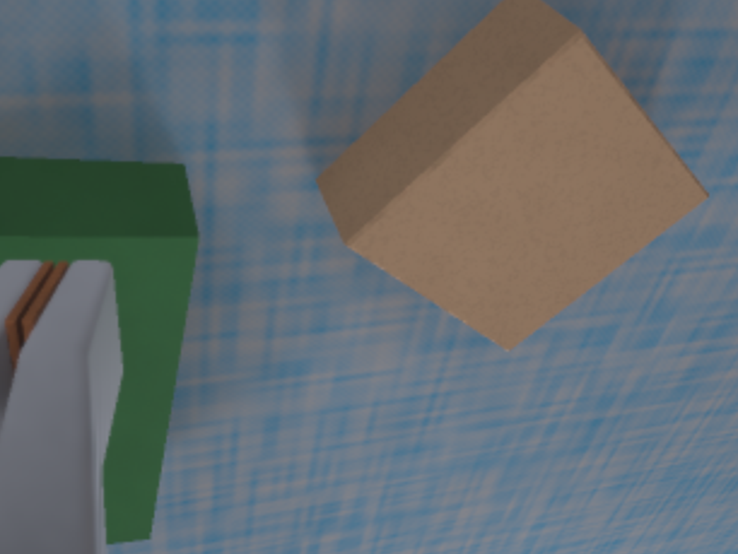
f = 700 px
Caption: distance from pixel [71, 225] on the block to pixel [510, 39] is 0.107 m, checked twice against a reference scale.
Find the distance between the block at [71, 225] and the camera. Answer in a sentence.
The depth is 0.144 m.
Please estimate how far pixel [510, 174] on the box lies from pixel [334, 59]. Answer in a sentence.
I get 0.05 m.
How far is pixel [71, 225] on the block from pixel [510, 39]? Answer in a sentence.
That's given as 0.107 m.
